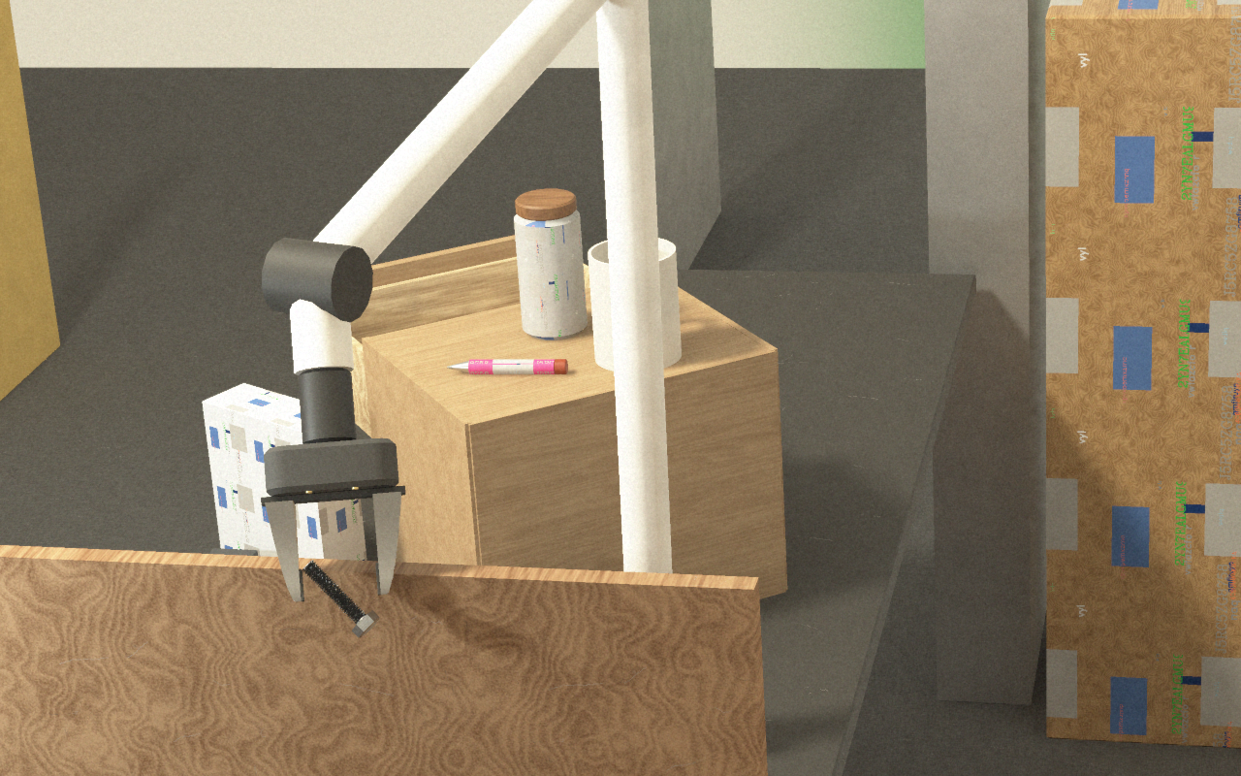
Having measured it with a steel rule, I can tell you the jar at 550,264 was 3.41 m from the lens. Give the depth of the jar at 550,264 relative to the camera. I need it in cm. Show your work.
Distance = 341.0 cm (as stated)
Answer: 341.0 cm
